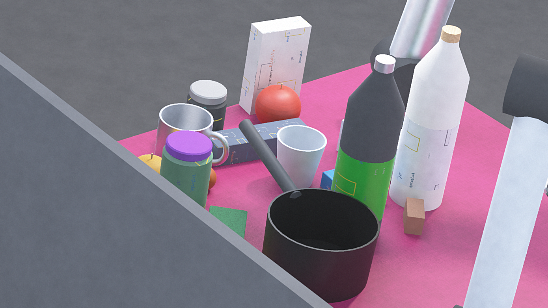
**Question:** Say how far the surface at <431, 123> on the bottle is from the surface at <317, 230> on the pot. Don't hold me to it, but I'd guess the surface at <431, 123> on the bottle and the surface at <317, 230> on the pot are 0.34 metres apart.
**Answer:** 0.25 metres.

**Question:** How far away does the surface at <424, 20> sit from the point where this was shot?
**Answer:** 3.01 metres.

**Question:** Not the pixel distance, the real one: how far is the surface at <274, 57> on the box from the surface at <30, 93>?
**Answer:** 0.75 metres.

